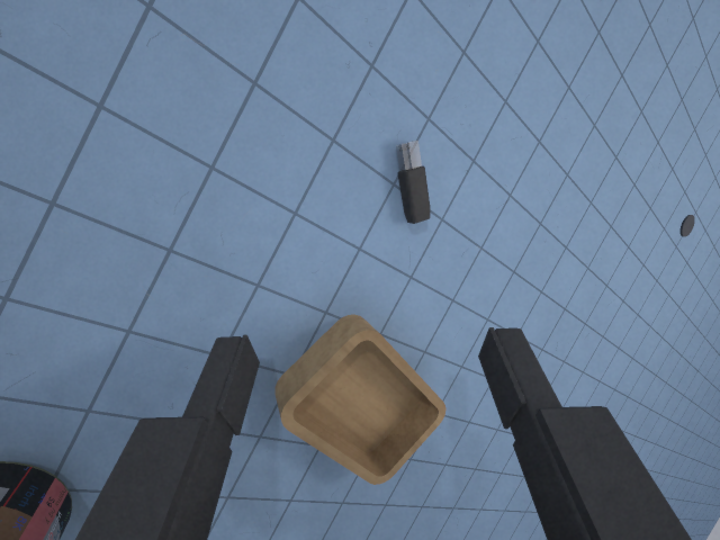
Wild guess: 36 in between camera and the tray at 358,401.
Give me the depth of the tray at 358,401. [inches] 8.3 in
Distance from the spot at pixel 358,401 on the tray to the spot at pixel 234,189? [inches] 6.3 in
